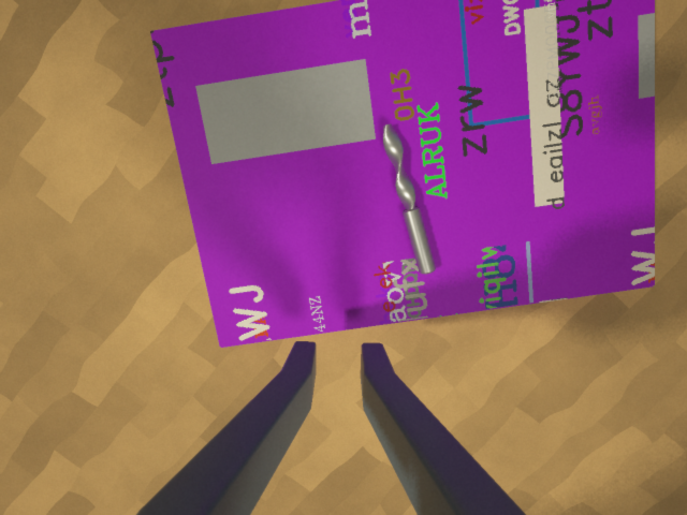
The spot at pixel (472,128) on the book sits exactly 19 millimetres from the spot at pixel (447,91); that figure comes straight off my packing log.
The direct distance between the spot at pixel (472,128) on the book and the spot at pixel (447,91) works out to 19 millimetres.
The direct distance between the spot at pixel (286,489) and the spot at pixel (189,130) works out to 199 millimetres.
